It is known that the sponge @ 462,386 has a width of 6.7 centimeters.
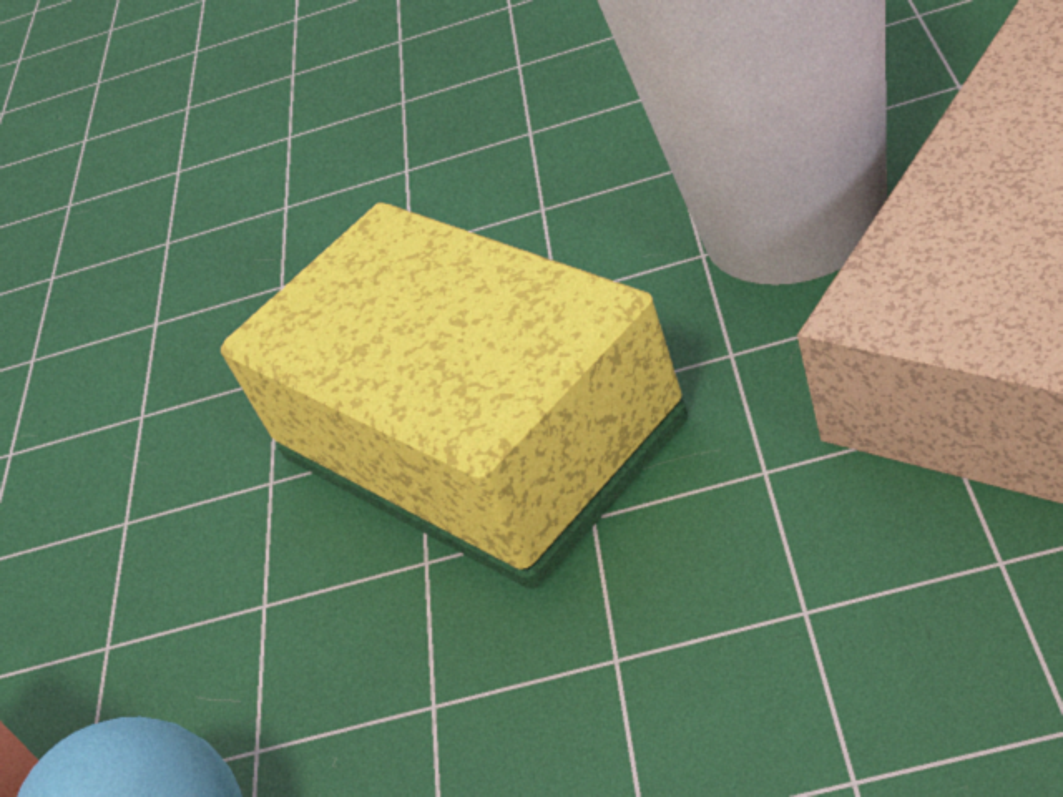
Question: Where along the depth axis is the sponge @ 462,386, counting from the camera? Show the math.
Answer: Physical size = 6.7 cm (from the question)
Opposite edges: (385, 510), (524, 251)
Size in pixels = sqrt((524 - 385)^2 + (510 - 251)^2) = 294 px
Focal length: about 1480 px
Depth = focal length * physical size / size in pixels = 1480 * 6.7 / 294 = 33.7 cm
